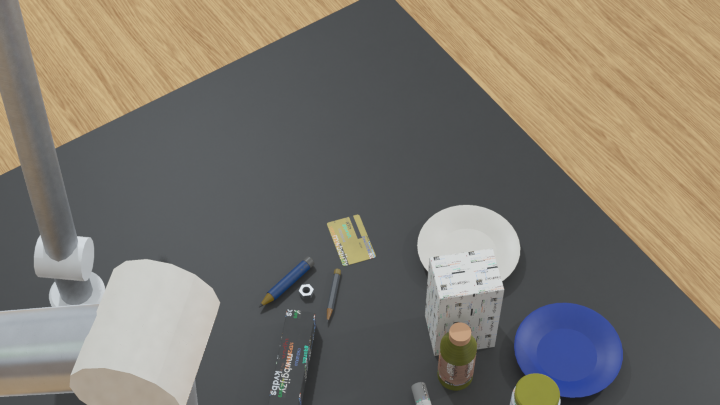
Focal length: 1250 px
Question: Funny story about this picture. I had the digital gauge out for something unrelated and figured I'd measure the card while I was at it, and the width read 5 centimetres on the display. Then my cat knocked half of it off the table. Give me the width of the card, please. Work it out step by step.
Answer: Physical size = 5.0 cm (from the question)
So the width is 5.0 cm.
